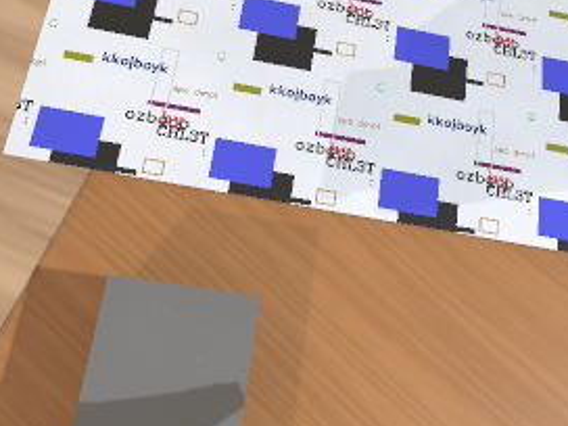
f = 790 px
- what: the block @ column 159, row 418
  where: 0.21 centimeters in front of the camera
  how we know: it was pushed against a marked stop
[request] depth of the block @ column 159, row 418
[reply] It looks closer to 19.9 centimeters, so I'd double-check that 0.21 centimeters.
